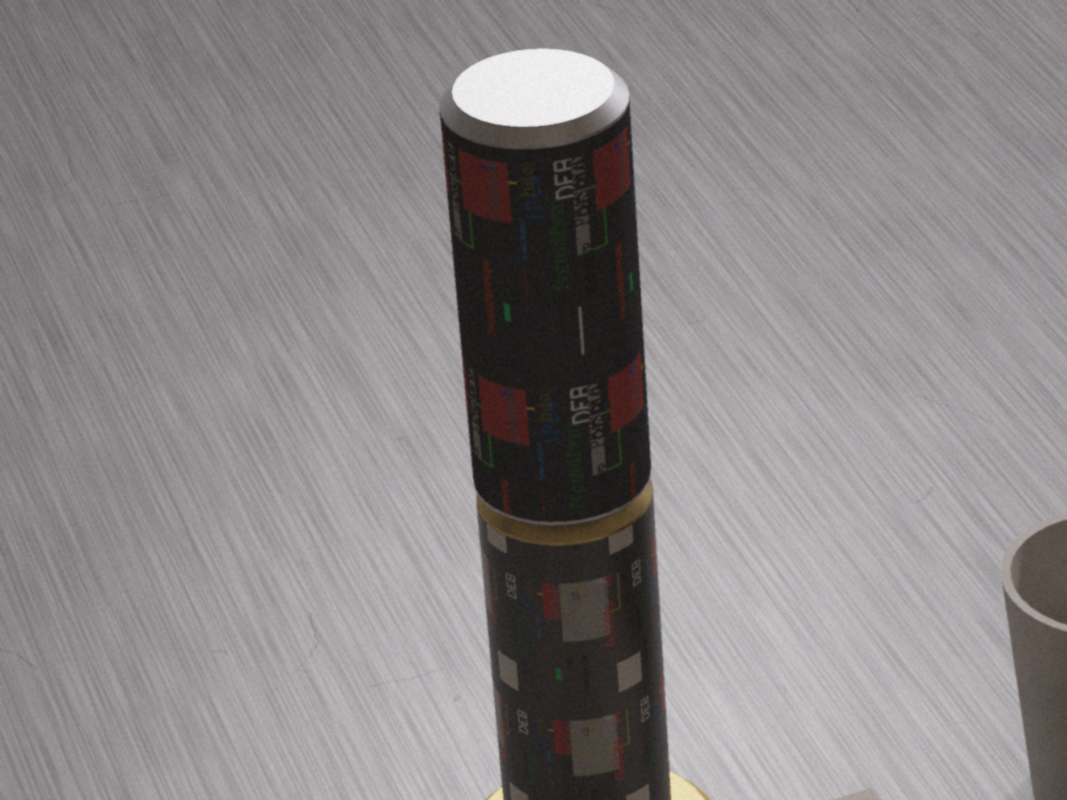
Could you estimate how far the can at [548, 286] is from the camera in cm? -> 105 centimetres
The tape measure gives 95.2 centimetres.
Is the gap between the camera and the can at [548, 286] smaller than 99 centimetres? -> yes
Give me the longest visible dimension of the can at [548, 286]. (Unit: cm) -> 12.7 centimetres
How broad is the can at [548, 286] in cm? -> 4.7 centimetres
